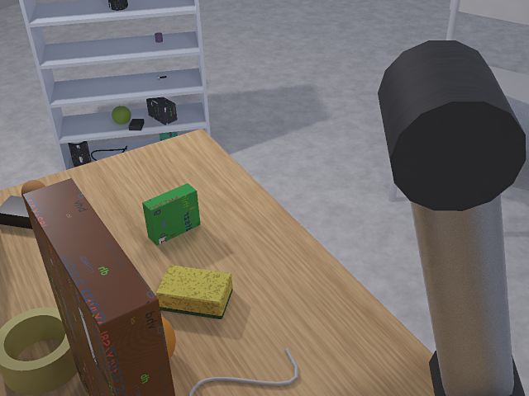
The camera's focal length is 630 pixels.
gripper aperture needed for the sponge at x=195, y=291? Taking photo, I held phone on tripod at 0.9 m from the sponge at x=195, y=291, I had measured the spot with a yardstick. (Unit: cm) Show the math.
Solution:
Distance = 90.0 cm (given)
Opposite edges: (190, 314), (197, 269)
Size in the image = sqrt((197 - 190)^2 + (314 - 269)^2) = 46 px
True size = distance * size in the image / focal length = 90.0 * 46 / 630 = 6.6 cm
